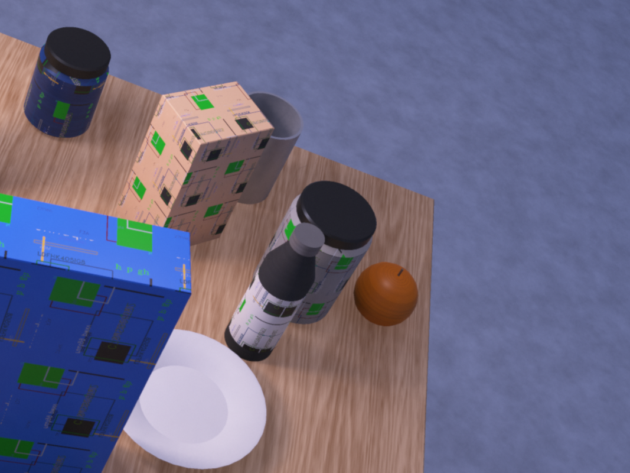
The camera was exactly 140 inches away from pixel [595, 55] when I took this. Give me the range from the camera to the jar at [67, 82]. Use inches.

about 54.3 inches

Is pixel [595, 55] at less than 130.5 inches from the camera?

nope

